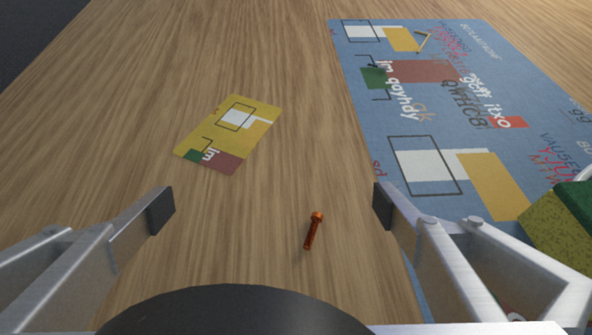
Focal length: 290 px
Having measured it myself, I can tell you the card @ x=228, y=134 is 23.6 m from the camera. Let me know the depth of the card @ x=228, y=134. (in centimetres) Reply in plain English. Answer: 23.6 m can't be right. It looks like about 23.6 centimeters.
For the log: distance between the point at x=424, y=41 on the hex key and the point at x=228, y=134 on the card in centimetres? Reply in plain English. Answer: Approximately 26.8 centimeters.
